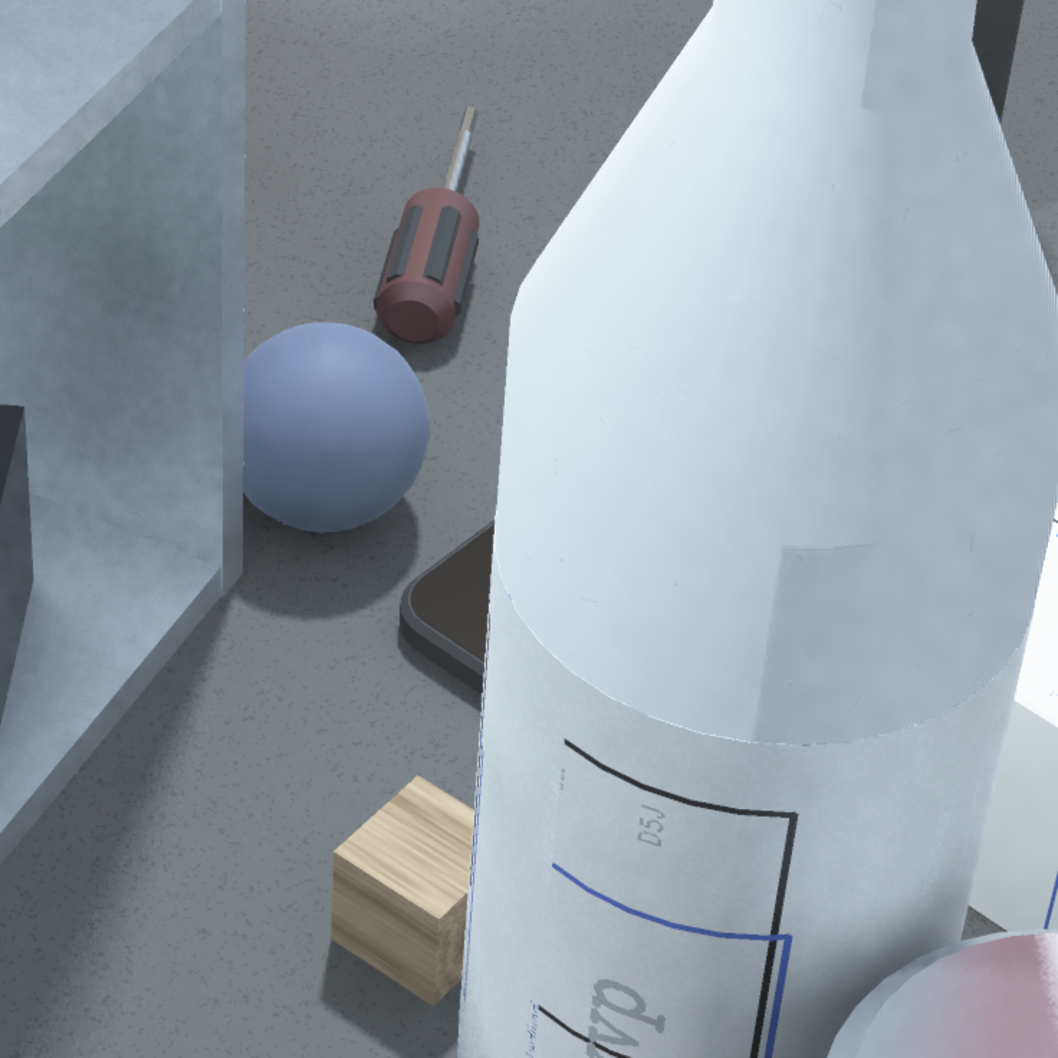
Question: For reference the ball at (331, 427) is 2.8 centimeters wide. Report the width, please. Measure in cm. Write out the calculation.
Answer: Actual span = 2.8 cm, as given
No estimate is needed, so the answer is 2.8 cm.
